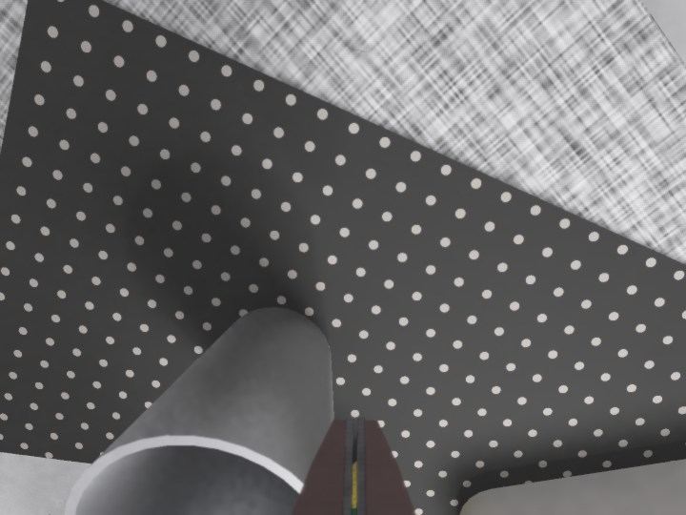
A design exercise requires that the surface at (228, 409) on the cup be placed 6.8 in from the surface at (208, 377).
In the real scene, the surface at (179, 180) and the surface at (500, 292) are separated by 6.2 in, point to point.
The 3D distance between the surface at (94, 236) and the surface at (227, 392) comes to 4.9 in.
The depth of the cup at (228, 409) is 5.1 in.
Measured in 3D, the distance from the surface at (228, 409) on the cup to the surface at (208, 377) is 0.9 in.
